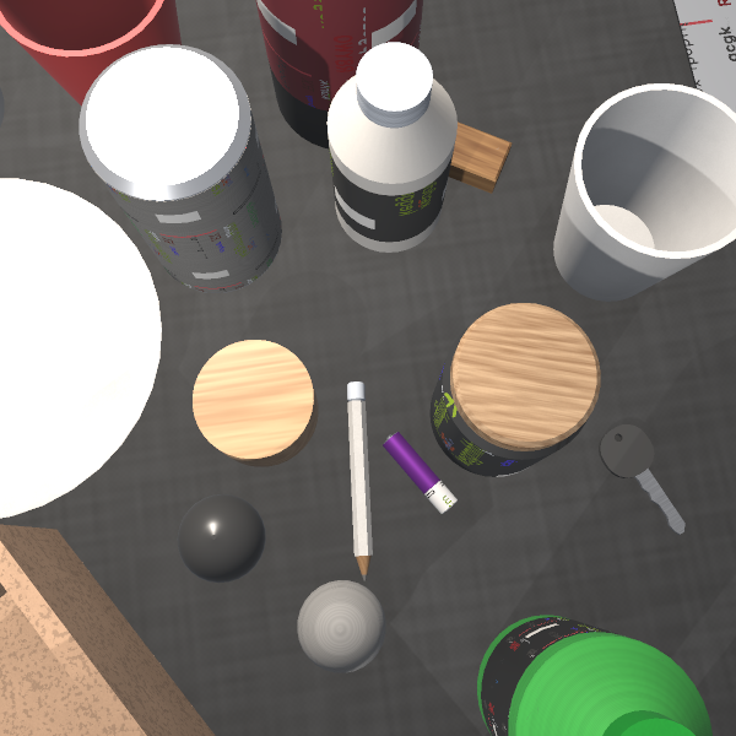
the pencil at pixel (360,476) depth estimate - 40 cm
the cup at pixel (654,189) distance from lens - 41 cm
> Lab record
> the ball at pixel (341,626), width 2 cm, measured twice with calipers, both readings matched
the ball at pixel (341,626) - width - 2 cm
